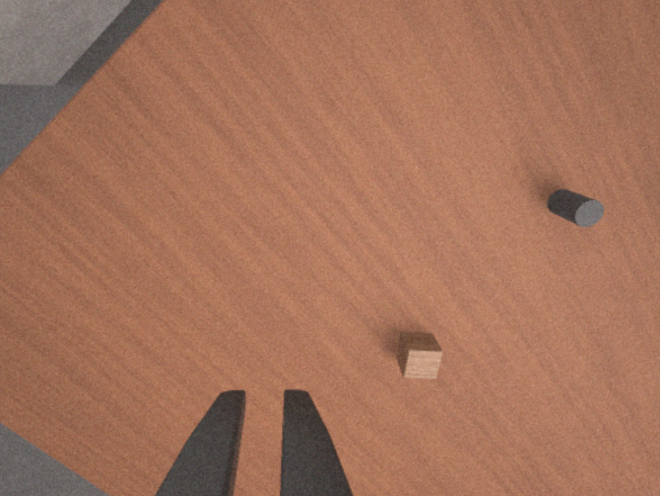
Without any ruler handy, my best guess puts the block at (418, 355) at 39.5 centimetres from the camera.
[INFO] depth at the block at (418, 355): 30.9 centimetres
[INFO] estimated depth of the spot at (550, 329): 34.1 centimetres
